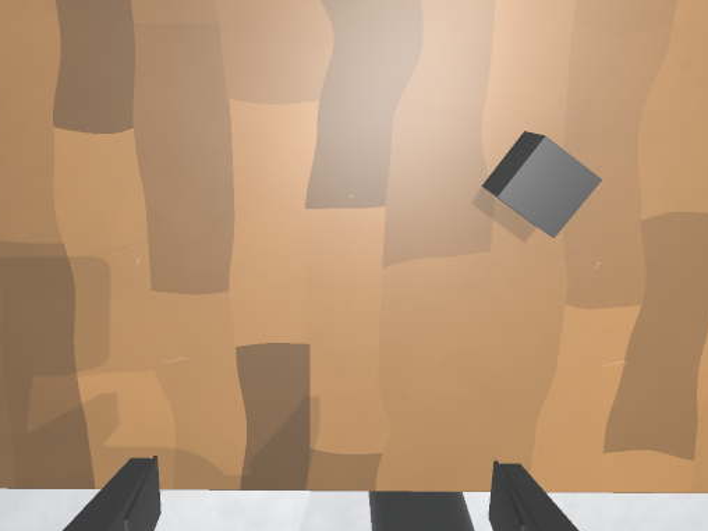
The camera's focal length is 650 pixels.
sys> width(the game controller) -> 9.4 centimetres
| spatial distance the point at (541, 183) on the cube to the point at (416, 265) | 7.4 centimetres. |
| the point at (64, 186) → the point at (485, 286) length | 21.1 centimetres. |
